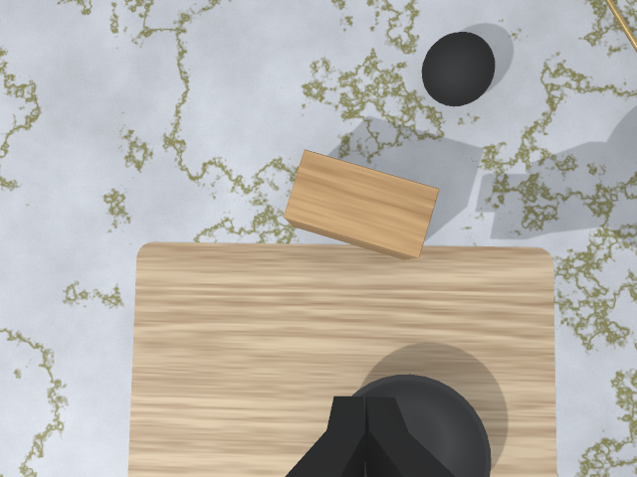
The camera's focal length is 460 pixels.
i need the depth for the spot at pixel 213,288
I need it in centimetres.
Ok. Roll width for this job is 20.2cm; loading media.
29.9cm

